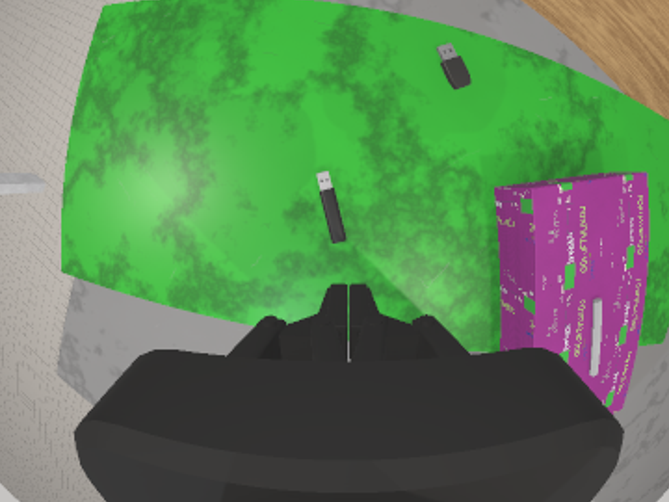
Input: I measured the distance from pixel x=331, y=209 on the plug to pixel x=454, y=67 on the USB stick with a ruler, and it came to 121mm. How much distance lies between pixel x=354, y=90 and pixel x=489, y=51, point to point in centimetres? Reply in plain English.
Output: The Euclidean distance from pixel x=354, y=90 to pixel x=489, y=51 measures 10.3cm.
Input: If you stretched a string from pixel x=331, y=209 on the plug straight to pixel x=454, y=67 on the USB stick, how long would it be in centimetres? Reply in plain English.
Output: From pixel x=331, y=209 on the plug to pixel x=454, y=67 on the USB stick it is 12.1cm.
